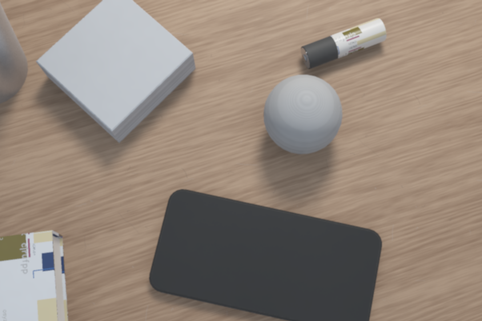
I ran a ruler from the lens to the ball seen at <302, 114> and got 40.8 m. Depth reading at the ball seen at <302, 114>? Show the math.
40.8 m can't be right, so I'll go by the picture.
Real size: about 5.5 cm
Opposite edges: (264, 114), (342, 114)
Size in the image = 342 - 264 = 78 px
Focal length: about 580 px
Depth = focal length * real size / size in the image = 580 * 5.5 / 78 = 40.9 cm
